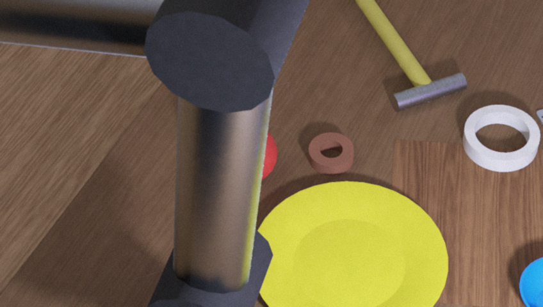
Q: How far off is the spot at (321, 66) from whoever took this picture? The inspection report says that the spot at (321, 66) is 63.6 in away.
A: 63.6 in
